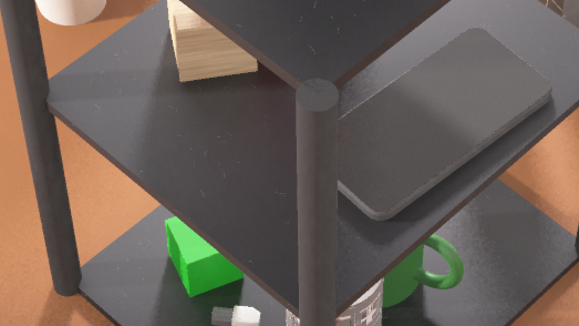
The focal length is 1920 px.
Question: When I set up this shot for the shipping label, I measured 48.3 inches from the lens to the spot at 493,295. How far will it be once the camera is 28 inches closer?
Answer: 20.3 inches

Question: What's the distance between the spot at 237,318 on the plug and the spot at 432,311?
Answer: About 4.9 inches

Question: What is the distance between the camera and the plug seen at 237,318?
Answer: About 47.5 inches

